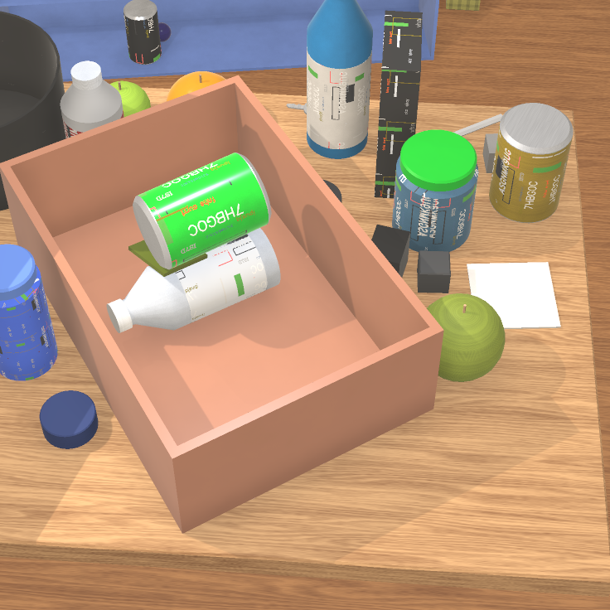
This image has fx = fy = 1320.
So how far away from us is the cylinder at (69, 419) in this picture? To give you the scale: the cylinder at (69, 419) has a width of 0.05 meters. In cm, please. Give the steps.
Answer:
Real size: about 5.0 cm, as given
Endpoints: (41, 426), (96, 412)
Size in the image = sqrt((96 - 41)^2 + (426 - 412)^2) = 57 px
Depth = focal length * real size / size in the image = 1320 * 5.0 / 57 = 115.8 cm
